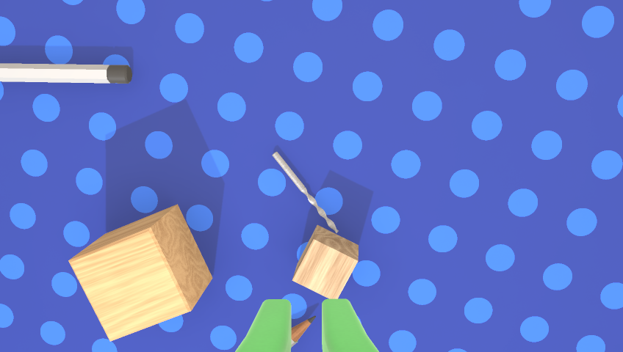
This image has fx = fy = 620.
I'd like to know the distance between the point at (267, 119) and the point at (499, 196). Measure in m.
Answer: About 0.147 m.
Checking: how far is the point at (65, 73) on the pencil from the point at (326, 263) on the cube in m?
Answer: About 0.192 m.
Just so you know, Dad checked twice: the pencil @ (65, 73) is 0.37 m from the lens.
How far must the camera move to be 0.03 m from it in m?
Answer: 0.34 m.
